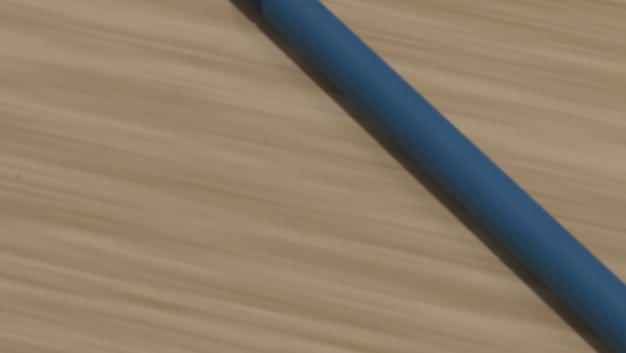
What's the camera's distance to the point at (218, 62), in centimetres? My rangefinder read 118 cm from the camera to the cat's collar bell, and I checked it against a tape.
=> ~49.2 centimetres
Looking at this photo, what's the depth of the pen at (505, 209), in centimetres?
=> ~45.4 centimetres
